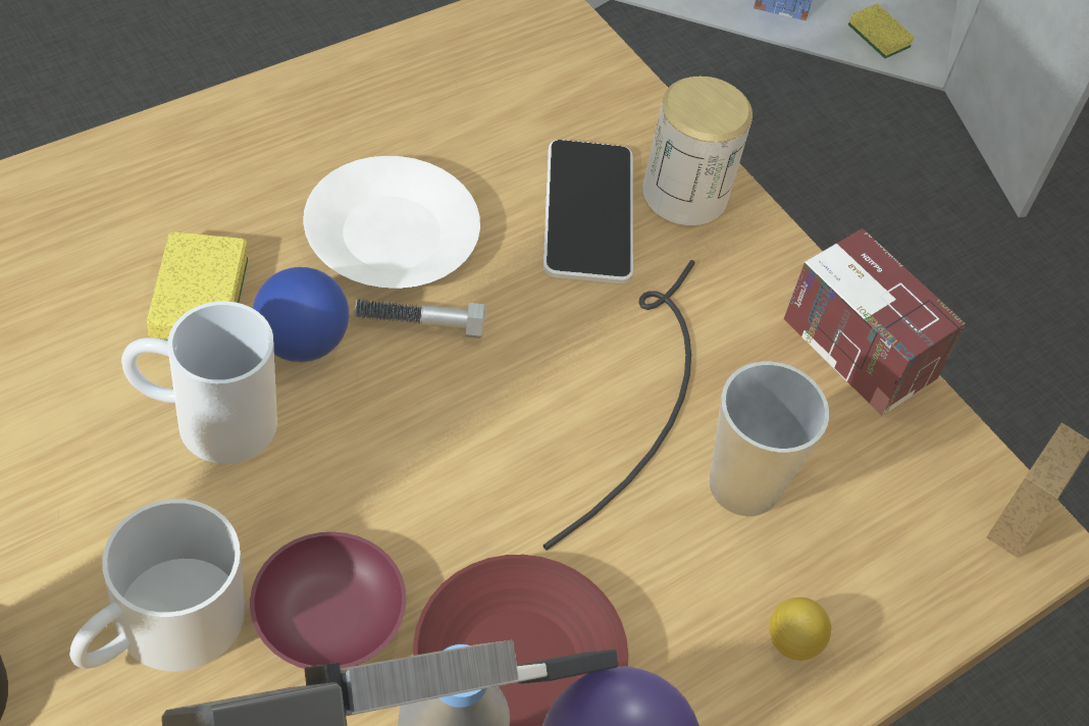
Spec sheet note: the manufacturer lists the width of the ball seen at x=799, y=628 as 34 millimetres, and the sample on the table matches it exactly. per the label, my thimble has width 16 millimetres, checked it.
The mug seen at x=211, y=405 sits 870 millimetres from the camera.
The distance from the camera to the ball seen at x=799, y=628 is 865 millimetres.
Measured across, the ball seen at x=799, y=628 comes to 34 millimetres.
